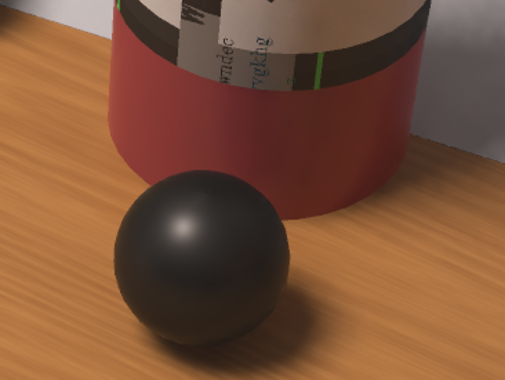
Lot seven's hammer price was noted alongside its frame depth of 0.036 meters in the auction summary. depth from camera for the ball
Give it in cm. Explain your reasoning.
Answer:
Actual span ≈ 3.9 cm
Opposite edges: (139, 320), (263, 196)
Span in pixels = √((263 - 139)² + (320 - 196)²) = 175 px
Focal length ≈ 2530 px
Distance from the camera = focal length × actual span / span in pixels = 2530 × 3.9 / 175 = 56.4 cm
